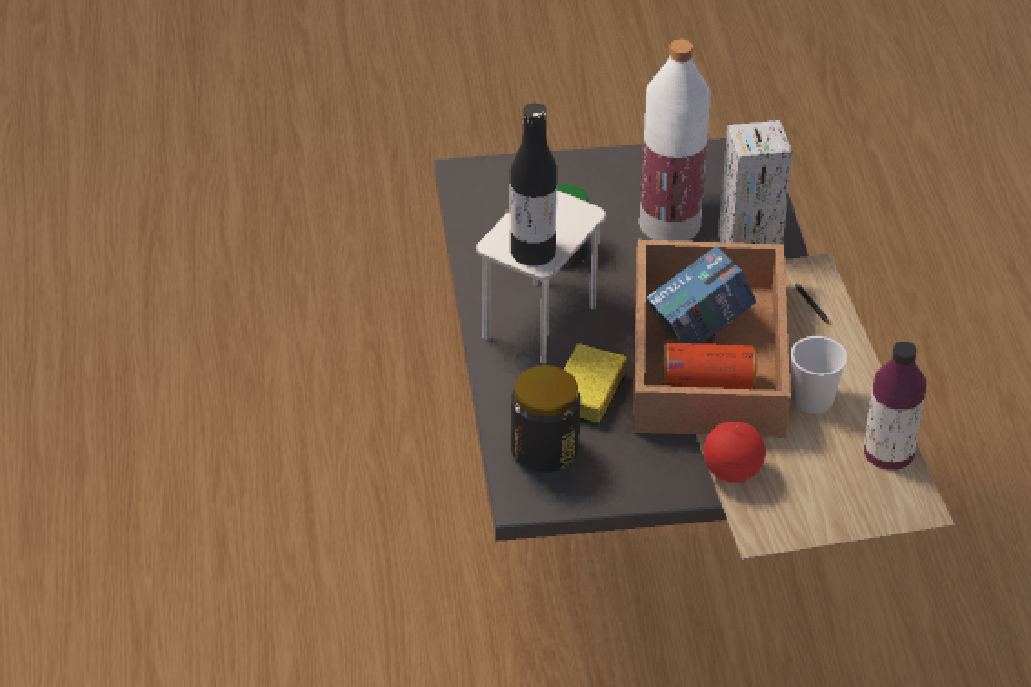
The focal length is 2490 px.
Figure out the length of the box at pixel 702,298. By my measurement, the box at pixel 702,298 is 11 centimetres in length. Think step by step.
True size ≈ 11.0 cm (as stated)
So the length is 11.0 cm.
